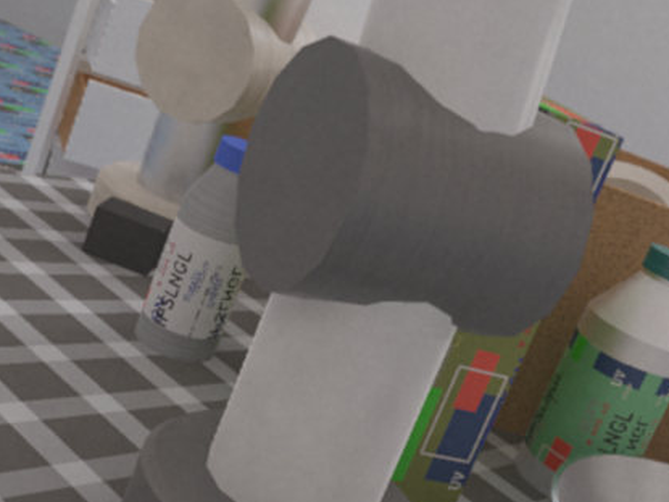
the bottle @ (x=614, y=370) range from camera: 23.3 inches
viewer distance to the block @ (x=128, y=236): 27.5 inches
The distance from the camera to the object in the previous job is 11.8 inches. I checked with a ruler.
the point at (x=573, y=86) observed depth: 154 inches
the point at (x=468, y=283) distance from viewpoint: 15 inches
